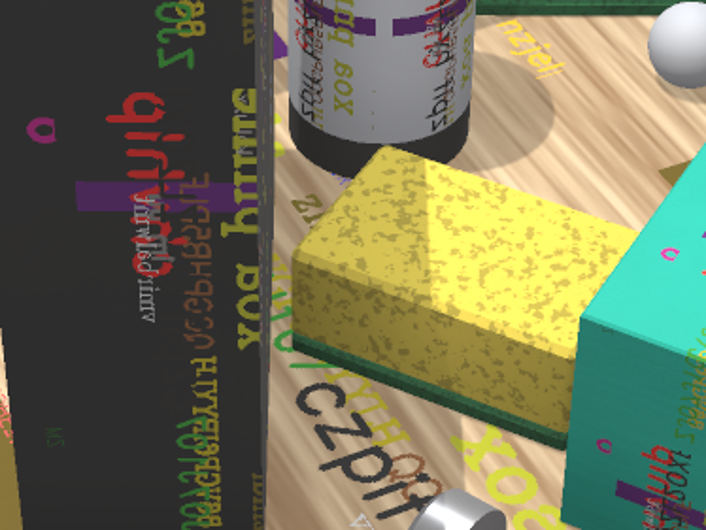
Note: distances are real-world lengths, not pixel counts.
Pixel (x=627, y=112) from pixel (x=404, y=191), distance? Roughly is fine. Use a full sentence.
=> As the crow flies, pixel (x=627, y=112) to pixel (x=404, y=191) is 0.12 m.
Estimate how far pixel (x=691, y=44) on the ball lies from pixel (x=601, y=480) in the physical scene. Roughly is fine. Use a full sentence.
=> As the crow flies, pixel (x=691, y=44) on the ball to pixel (x=601, y=480) is 0.19 m.
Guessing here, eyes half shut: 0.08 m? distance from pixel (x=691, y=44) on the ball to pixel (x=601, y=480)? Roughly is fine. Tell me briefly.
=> Straight-line distance, pixel (x=691, y=44) on the ball to pixel (x=601, y=480): 0.19 m.
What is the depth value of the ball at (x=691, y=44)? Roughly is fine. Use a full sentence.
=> Measured from the camera, the ball at (x=691, y=44) is 0.79 m away.
